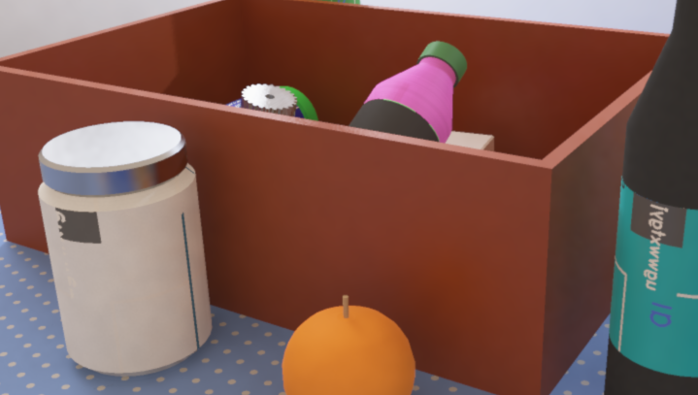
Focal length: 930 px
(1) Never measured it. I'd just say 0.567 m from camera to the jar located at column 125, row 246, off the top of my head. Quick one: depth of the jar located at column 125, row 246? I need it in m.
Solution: 0.437
